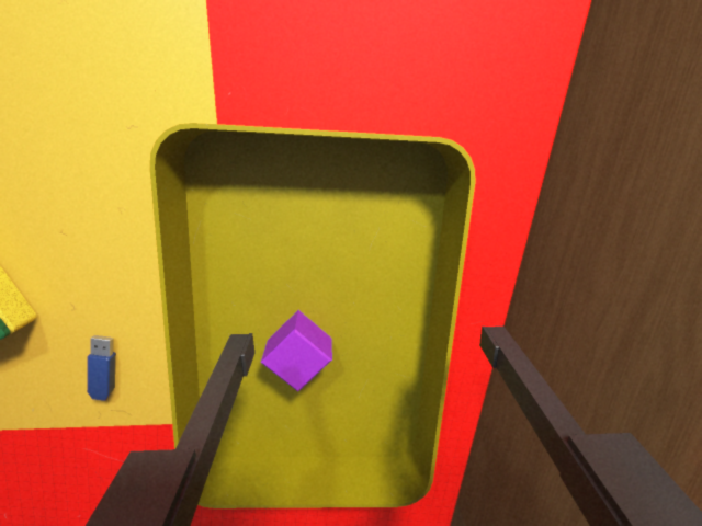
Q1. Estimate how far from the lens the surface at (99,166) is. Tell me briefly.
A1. Maybe 22.9 centimetres.

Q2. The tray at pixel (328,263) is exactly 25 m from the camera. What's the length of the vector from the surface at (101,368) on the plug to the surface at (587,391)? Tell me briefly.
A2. Roughly 42.4 centimetres.

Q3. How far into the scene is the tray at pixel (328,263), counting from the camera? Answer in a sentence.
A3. It looks closer to 25 centimetres, so I'd double-check that 25 m.

